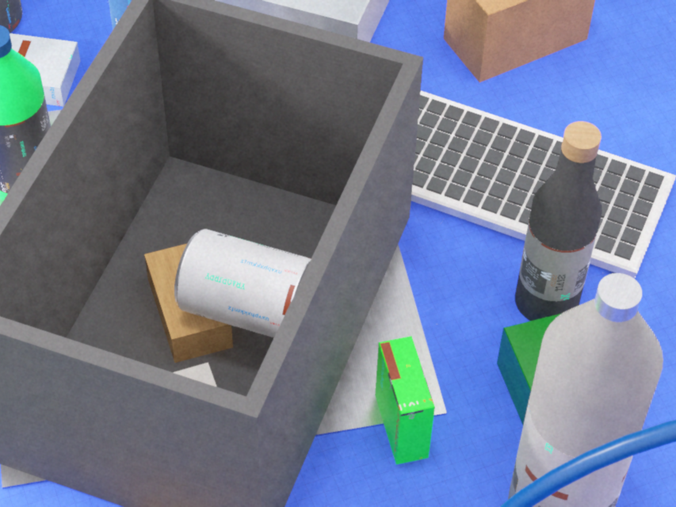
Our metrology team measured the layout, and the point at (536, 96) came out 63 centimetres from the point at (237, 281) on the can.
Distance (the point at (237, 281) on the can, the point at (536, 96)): 63 centimetres
